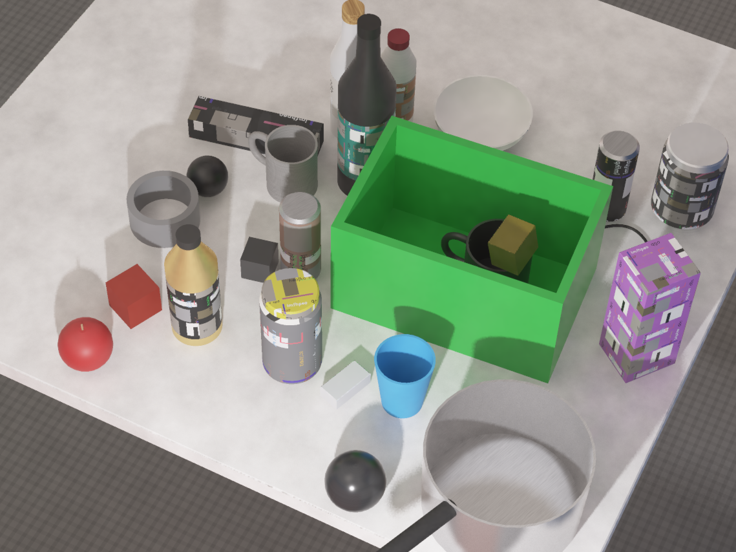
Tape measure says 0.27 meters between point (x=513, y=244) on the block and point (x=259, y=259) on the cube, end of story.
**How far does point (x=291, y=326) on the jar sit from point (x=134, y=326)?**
I get 0.21 meters.

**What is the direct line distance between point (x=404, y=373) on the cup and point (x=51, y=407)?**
0.94 meters

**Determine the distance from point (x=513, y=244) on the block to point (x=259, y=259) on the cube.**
The answer is 0.27 meters.

